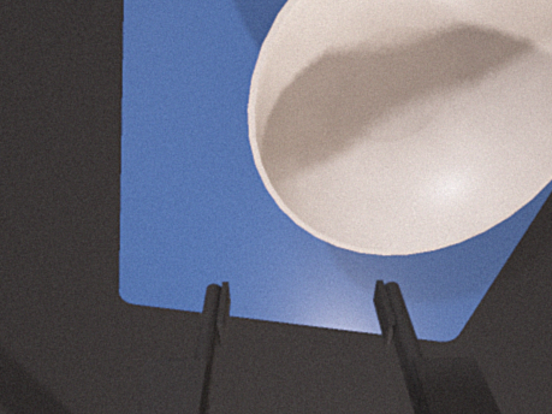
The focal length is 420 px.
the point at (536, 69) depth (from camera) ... 8 inches
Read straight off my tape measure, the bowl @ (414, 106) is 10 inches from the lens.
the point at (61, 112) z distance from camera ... 10 inches
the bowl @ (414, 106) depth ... 10 inches
